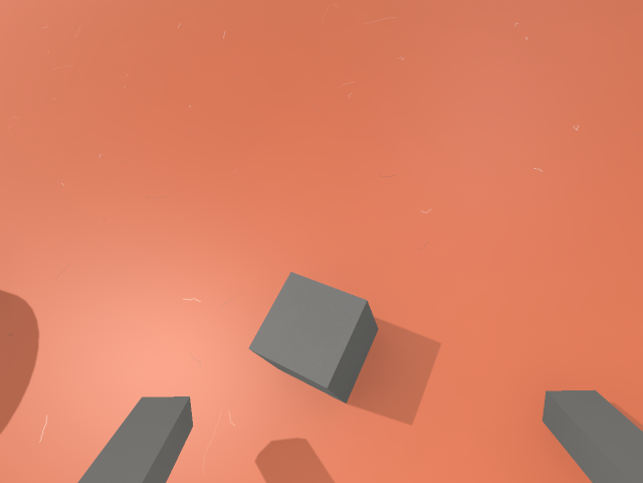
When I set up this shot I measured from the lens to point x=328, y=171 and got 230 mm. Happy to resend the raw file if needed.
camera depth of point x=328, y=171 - 230 mm
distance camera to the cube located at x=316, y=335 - 144 mm
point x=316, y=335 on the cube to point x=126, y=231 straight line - 165 mm
